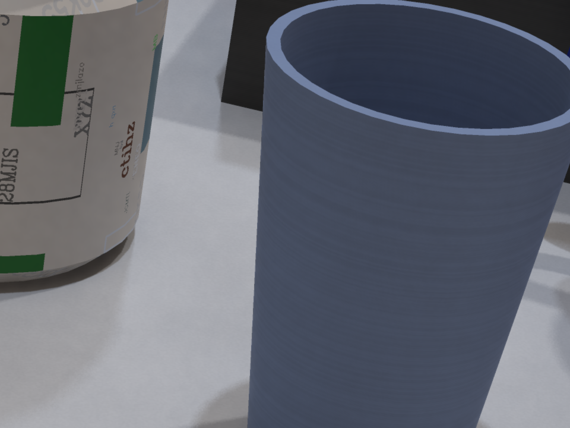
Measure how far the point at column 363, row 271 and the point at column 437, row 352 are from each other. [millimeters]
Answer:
26 millimetres.
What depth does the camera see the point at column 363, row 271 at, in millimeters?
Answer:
472 millimetres.
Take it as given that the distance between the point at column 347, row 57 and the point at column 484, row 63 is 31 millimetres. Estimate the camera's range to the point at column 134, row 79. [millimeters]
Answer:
572 millimetres.
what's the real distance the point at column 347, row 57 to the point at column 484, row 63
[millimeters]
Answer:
31 millimetres.
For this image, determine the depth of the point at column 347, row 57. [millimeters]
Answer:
514 millimetres.
